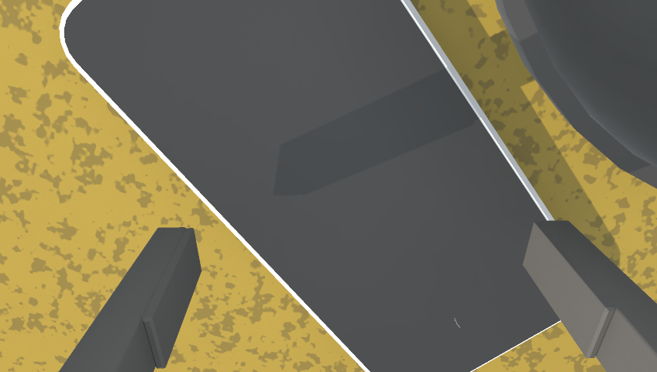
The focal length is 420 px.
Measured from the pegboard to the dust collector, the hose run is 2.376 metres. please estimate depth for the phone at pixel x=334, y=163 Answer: 0.109 metres.
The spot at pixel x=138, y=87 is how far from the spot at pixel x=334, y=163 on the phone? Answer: 0.051 metres.
